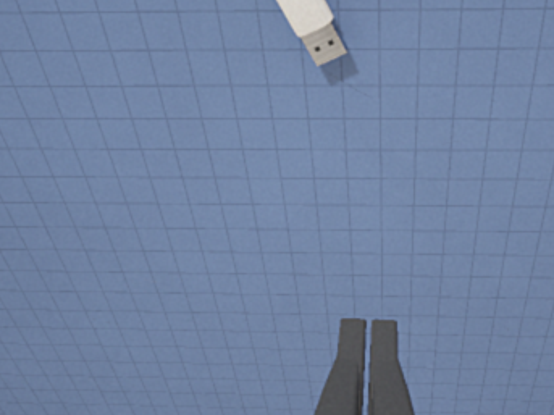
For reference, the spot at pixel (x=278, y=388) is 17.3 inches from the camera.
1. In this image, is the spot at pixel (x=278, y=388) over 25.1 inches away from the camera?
no
